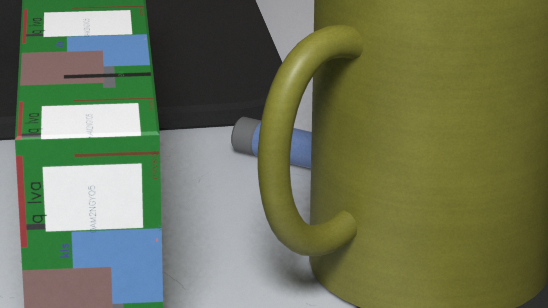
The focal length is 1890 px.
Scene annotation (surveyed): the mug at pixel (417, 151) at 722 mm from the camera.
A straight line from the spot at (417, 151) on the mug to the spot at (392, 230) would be 37 mm long.
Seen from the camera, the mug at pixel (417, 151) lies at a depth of 722 mm.
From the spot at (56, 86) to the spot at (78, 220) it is 54 mm.
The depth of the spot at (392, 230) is 740 mm.
